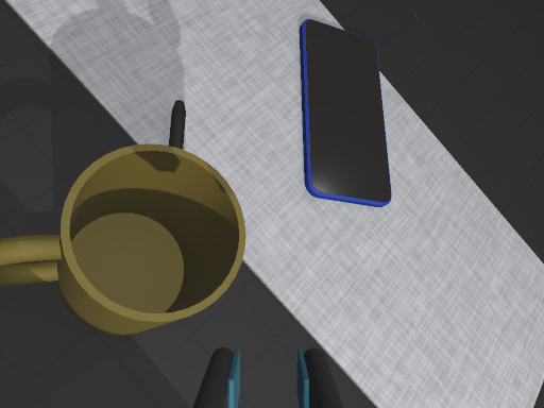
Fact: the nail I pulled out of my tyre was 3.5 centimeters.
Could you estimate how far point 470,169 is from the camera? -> 41.4 centimeters
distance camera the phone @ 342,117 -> 35.2 centimeters
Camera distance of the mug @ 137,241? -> 26.3 centimeters
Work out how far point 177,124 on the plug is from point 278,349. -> 15.5 centimeters
